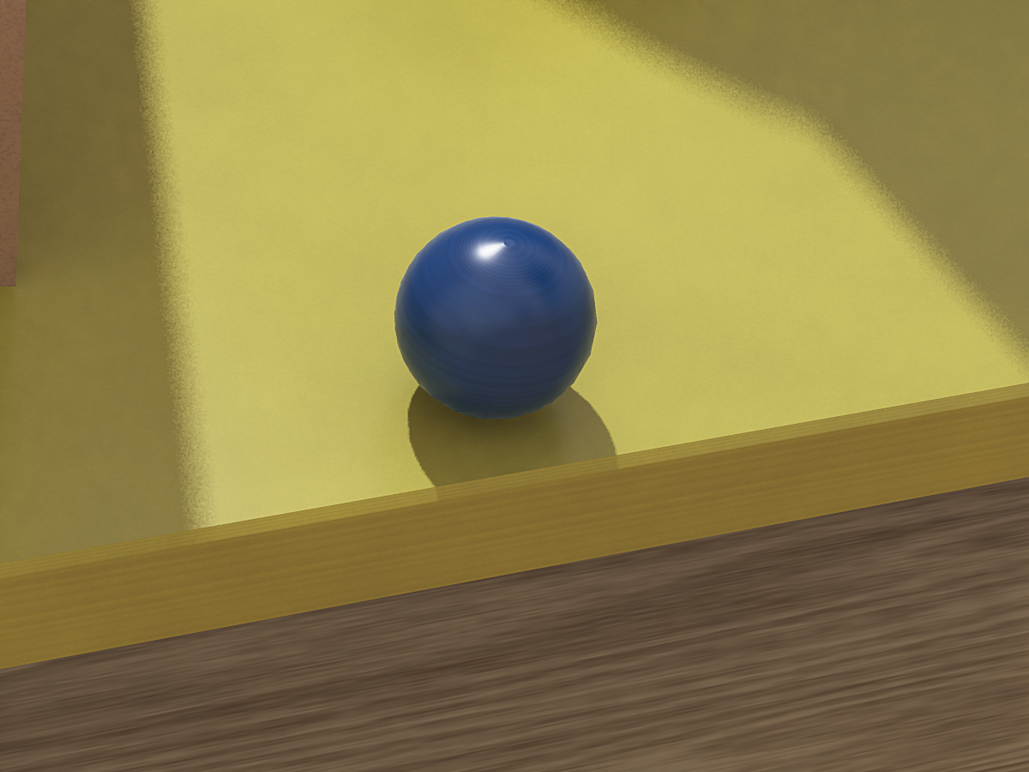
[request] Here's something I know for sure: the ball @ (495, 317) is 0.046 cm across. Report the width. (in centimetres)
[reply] That 0.046 cm doesn't fit this picture. I'd estimate 3.9 cm.
